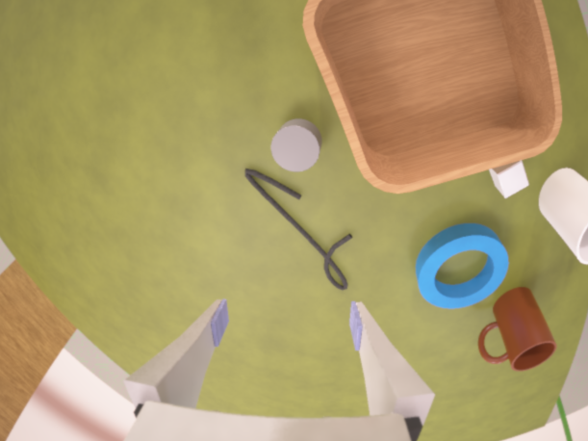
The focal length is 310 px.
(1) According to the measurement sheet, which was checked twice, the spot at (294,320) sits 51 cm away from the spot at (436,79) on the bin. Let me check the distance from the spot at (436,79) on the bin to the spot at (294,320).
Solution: 51 cm
